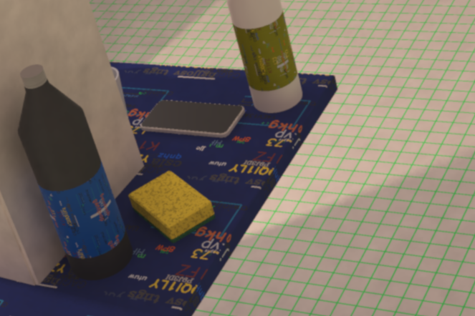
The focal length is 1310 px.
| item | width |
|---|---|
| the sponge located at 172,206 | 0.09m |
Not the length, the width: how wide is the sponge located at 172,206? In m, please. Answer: 0.09m.
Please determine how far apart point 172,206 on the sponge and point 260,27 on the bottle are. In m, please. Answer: 0.34m.
